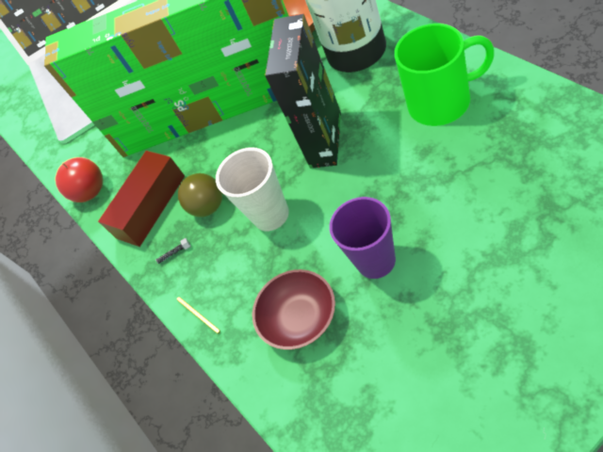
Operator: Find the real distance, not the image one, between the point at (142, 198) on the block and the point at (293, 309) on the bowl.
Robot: 25.9 centimetres
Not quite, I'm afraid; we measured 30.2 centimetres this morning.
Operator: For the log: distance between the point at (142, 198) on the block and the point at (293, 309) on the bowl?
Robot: 30.2 centimetres
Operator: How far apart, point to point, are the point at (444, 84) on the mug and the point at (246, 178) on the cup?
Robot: 30.3 centimetres
